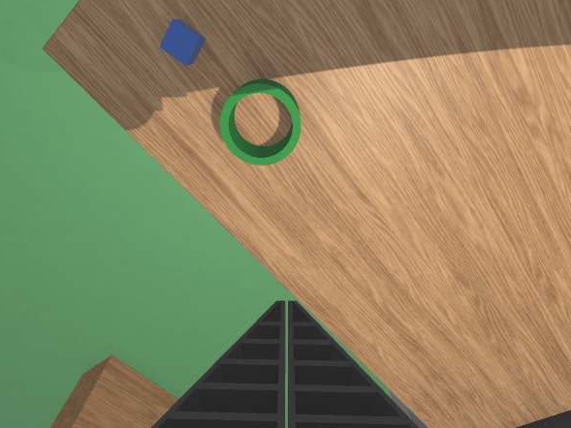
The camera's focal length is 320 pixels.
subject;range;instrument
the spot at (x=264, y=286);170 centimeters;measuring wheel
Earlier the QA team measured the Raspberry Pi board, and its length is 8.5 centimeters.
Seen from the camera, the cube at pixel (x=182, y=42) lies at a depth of 37 centimeters.
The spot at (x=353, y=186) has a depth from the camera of 49 centimeters.
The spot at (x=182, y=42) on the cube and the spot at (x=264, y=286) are 146 centimeters apart.
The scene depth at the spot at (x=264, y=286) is 170 centimeters.
